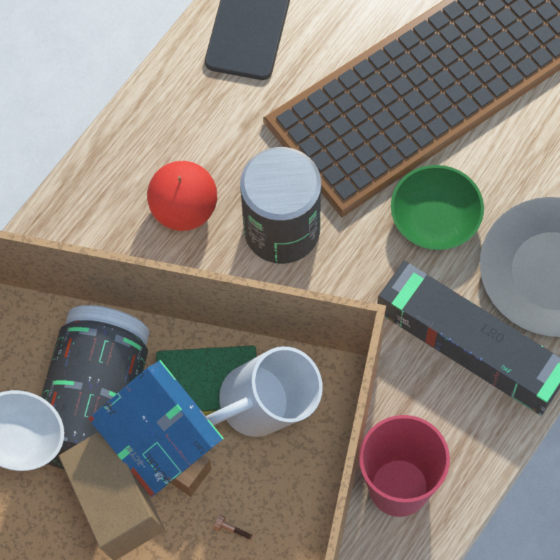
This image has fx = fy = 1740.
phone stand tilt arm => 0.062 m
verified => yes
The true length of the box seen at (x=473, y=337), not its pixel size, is 0.2 m.
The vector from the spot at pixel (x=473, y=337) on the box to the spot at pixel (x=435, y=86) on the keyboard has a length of 0.3 m.
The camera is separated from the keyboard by 1.7 m.
